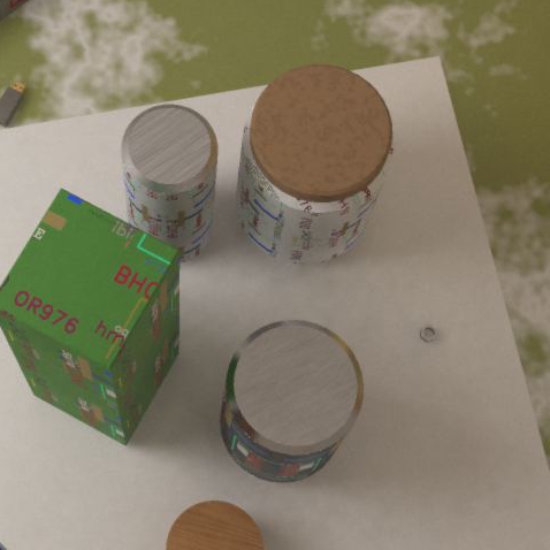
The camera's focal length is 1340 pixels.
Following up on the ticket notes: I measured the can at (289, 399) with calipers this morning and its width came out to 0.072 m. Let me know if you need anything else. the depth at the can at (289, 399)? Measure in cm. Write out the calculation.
Actual size = 7.2 cm (as stated)
Edges: (231, 362), (343, 437)
Size in the image = √((343 − 231)² + (437 − 362)²) = 135 px
Depth = focal length × actual size / size in the image = 1340 × 7.2 / 135 = 71.5 cm
